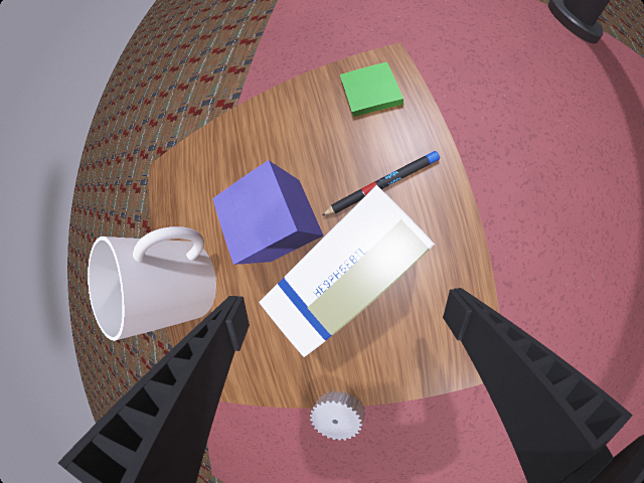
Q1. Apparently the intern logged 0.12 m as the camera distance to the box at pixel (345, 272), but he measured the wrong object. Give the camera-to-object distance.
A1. Approximately 0.11 m.

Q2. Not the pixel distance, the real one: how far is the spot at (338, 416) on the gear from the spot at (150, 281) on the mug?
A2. It's about 0.194 m.

